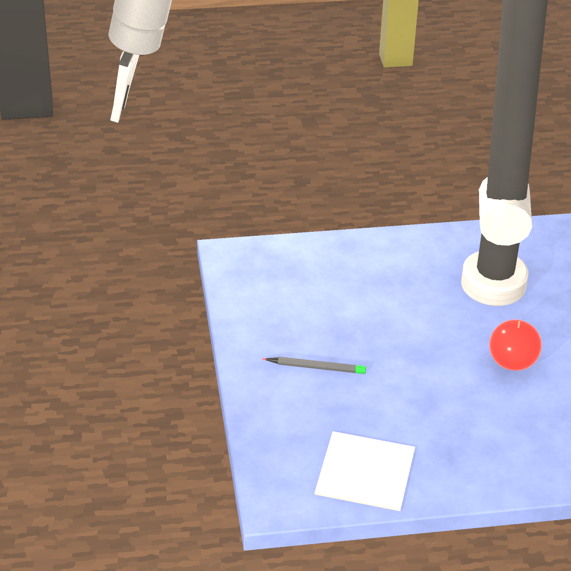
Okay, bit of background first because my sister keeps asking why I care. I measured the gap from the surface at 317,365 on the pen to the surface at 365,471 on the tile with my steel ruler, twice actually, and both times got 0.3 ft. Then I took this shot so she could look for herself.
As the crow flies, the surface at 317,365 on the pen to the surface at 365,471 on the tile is 0.3 ft.
